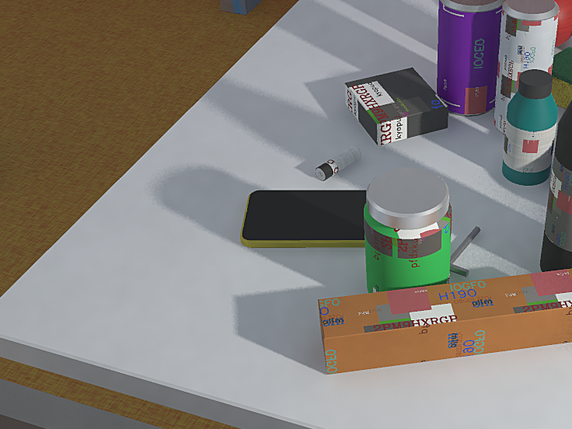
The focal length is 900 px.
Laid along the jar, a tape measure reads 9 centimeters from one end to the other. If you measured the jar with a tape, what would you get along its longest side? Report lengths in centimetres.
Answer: 9
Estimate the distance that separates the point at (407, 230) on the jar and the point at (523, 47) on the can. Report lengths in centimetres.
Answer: 26.5
